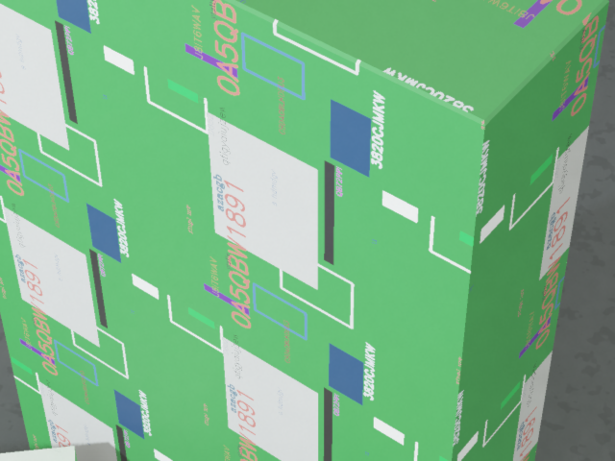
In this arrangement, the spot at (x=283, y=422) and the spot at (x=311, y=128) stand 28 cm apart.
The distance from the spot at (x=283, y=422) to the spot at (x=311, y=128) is 28 cm.
